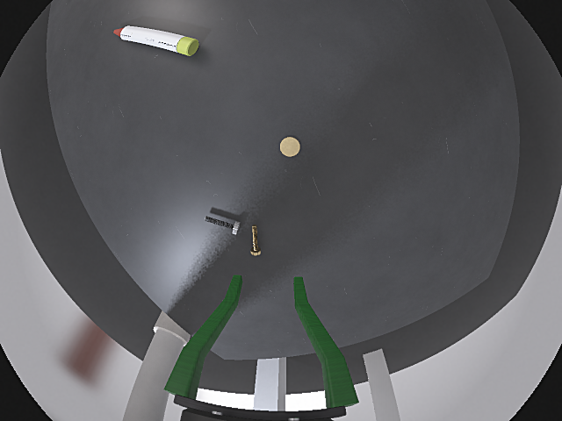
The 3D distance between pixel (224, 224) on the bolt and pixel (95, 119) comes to 0.231 metres.
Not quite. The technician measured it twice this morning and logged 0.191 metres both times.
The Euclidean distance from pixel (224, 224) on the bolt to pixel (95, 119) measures 0.191 metres.
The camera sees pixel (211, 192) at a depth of 0.159 metres.
